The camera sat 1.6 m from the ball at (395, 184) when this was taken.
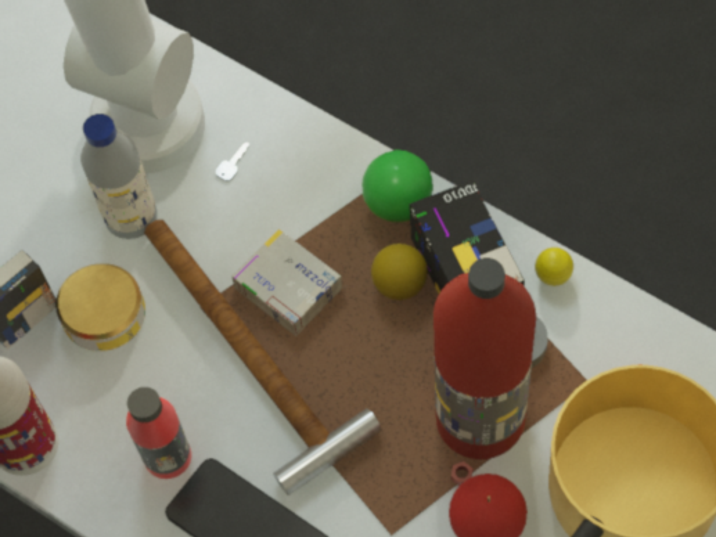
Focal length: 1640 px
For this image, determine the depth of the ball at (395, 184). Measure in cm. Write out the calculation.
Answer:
Distance from the camera = 160.0 cm (your figure)
Answer: 160.0 cm
